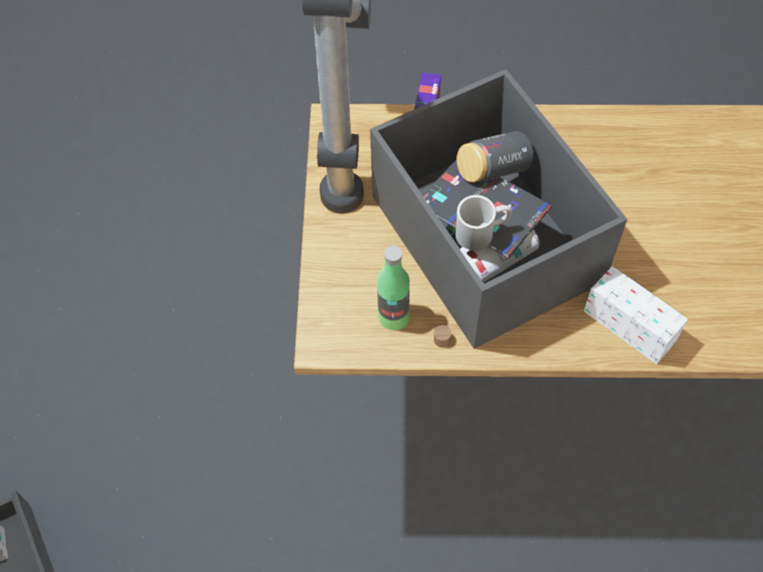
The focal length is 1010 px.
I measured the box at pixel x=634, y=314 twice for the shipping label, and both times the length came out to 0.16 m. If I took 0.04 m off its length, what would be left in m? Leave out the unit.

0.12

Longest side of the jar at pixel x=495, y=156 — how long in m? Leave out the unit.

0.14

